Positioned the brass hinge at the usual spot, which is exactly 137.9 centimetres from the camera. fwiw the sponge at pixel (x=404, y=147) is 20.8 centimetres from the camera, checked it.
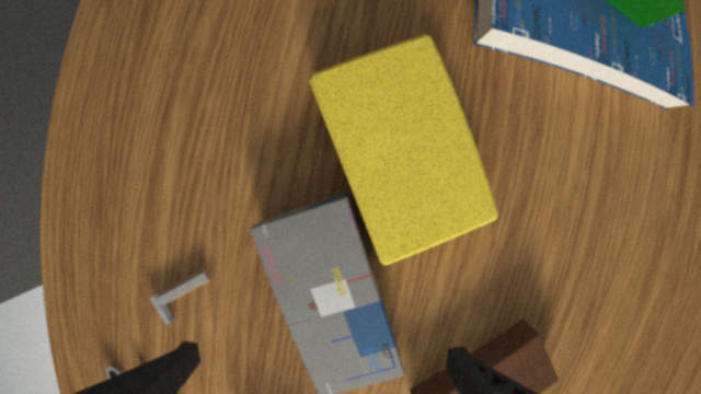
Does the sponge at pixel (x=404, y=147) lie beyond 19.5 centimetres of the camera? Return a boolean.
True

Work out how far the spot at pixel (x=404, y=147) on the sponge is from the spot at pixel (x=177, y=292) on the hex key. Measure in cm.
It comes to 19.9 centimetres.

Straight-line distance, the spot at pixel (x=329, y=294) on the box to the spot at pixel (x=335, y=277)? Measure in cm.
It comes to 1.3 centimetres.

